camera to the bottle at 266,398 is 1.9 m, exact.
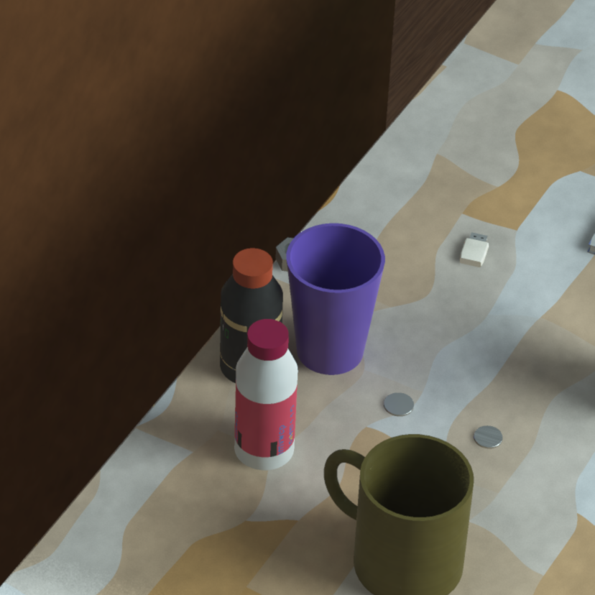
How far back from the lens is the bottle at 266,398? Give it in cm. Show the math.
Distance = 190.0 cm (as stated)
So the depth is 190.0 cm.
